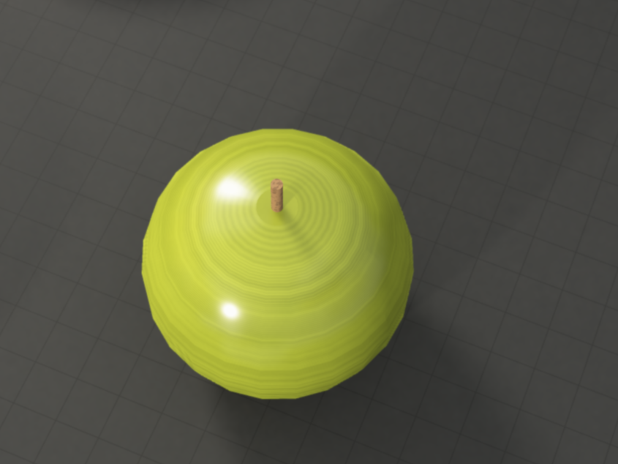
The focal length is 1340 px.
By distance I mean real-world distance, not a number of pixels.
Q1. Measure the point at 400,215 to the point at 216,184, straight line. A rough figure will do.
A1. Approx. 0.04 m.

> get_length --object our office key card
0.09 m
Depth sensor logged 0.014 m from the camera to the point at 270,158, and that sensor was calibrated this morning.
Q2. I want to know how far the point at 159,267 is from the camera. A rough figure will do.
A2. Approx. 0.29 m.

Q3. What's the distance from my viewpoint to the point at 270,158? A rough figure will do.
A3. It looks closer to 0.29 m, so I'd double-check that 0.014 m.

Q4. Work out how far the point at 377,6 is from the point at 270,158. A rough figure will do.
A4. Approx. 0.1 m.

